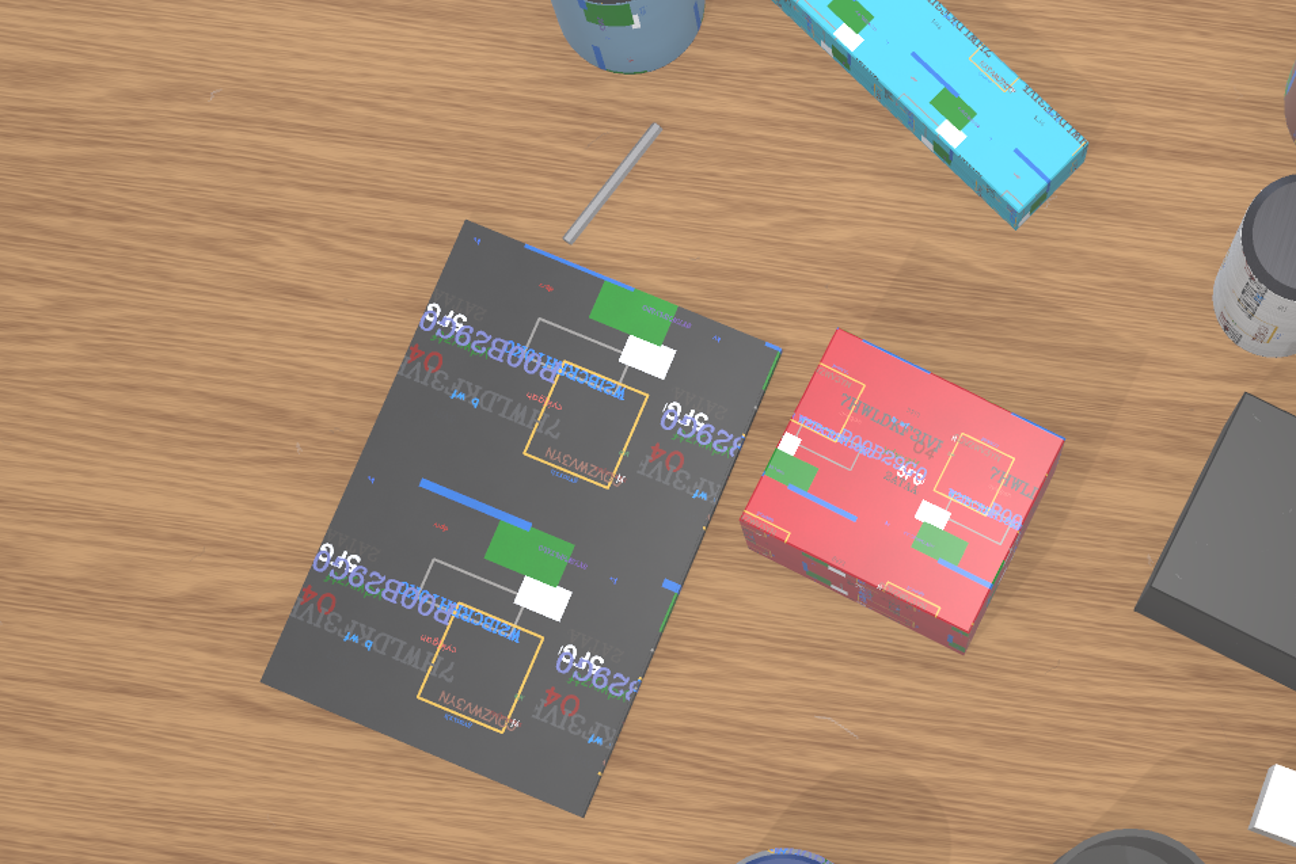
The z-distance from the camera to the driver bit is 1.53 m.
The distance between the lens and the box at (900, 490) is 1.41 m.
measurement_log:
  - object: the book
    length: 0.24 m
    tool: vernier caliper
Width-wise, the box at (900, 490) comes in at 0.11 m.
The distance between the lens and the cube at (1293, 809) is 1.6 m.
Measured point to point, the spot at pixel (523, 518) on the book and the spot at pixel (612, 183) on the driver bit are 0.17 m apart.
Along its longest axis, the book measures 0.24 m.
